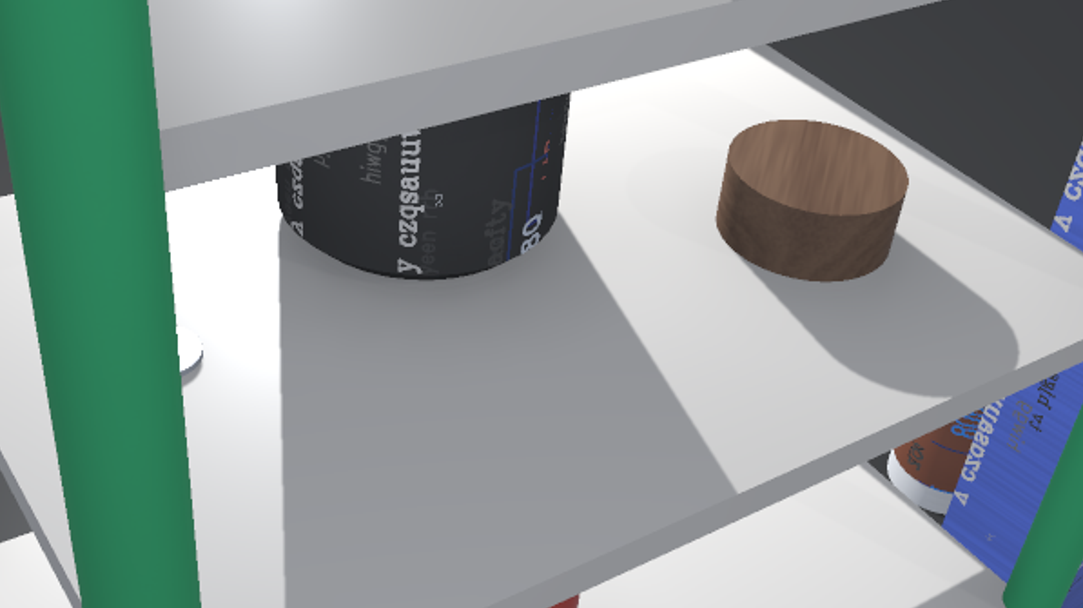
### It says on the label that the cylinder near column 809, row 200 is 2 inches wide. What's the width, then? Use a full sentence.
The span of the cylinder near column 809, row 200 from edge to edge is 2 inches.

